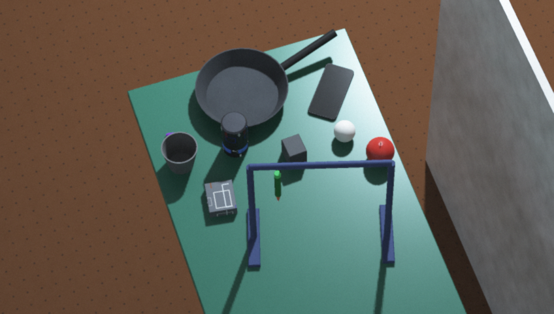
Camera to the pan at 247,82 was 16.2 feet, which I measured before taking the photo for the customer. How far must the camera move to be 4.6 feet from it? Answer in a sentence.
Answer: That comes to 11.6 feet.
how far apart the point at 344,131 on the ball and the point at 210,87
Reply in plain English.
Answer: Straight-line distance, the point at 344,131 on the ball to the point at 210,87: 1.2 feet.
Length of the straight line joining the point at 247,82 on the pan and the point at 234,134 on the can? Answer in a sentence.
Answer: The Euclidean distance from the point at 247,82 on the pan to the point at 234,134 on the can measures 0.8 feet.
